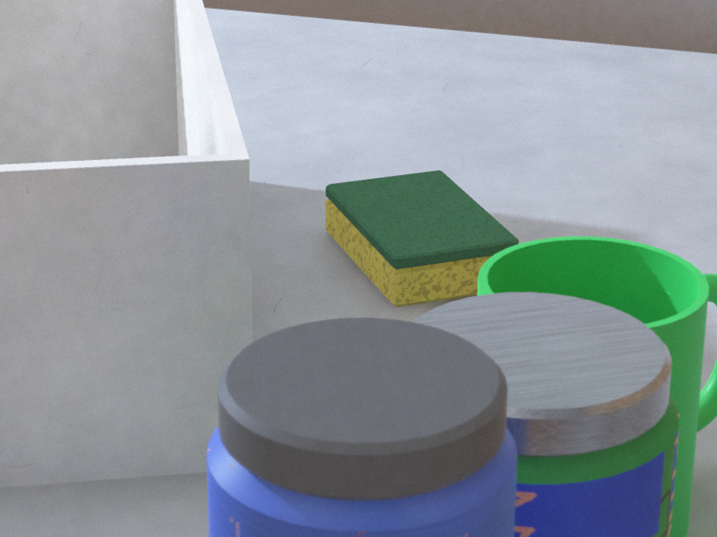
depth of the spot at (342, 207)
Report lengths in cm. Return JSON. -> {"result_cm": 87}
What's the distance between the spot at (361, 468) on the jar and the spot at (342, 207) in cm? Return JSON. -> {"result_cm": 44.6}
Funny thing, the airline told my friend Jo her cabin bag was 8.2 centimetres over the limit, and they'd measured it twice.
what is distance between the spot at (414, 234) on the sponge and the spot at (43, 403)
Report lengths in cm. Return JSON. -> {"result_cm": 21.9}
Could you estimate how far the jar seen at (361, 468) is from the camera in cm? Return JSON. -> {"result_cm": 43}
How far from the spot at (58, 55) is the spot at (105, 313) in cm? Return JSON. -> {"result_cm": 29.4}
